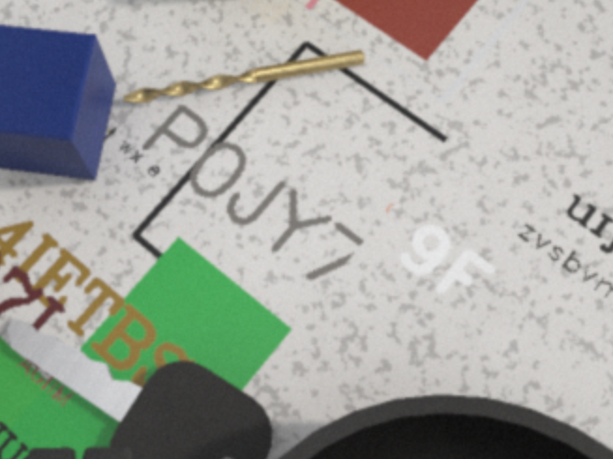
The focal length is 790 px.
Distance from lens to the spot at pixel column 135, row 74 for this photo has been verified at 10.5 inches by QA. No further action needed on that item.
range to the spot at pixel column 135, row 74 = 10.5 inches
